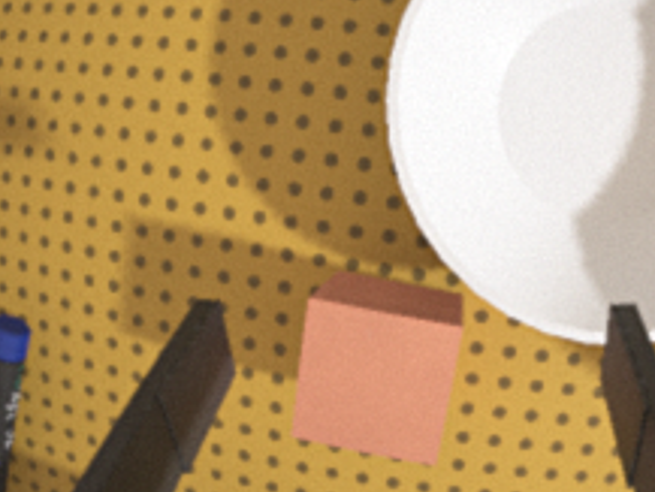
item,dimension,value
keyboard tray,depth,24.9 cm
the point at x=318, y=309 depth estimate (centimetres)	16.5
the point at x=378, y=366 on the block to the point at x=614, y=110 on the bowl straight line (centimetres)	10.3
